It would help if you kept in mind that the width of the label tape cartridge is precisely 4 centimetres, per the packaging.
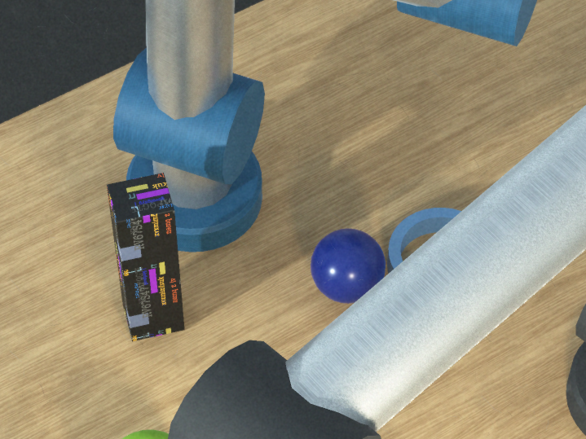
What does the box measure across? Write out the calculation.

Distance ≈ 147.4 cm
Edge pixels: (116, 261), (178, 252)
Apparent size = √((178 − 116)² + (261 − 252)²) = 63 px
Focal length ≈ 1770 px
True size = distance × apparent size / focal length = 147.4 × 63 / 1770 = 5.2 cm
